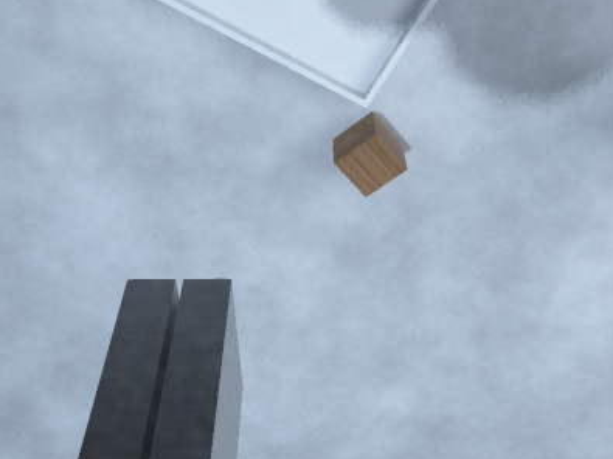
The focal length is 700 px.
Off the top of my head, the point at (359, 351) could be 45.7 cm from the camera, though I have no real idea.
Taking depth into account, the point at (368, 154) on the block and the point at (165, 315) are 29.7 cm apart.
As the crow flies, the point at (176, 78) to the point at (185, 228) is 9.7 cm.
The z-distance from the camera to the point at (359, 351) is 48.2 cm.
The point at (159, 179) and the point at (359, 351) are 18.1 cm apart.
